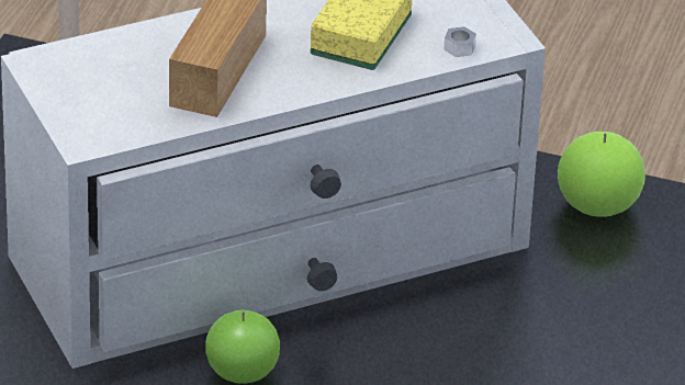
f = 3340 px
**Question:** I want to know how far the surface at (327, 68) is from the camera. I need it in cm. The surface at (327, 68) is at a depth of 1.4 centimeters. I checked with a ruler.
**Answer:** About 295 centimeters, going by the photo. Is 1.4 centimeters a typo?

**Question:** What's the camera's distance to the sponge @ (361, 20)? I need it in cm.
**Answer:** About 296 centimeters

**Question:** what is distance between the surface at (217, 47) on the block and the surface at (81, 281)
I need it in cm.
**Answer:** About 24 centimeters

